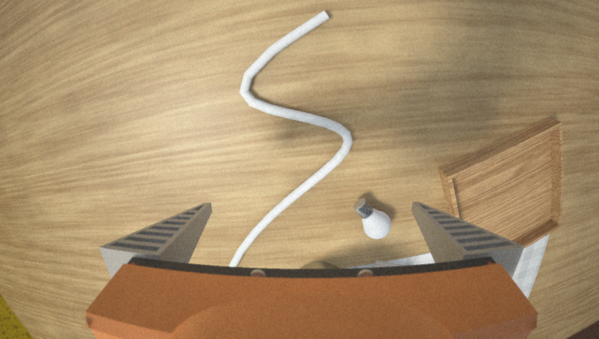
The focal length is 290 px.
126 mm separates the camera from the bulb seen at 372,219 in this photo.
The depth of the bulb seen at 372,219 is 126 mm.
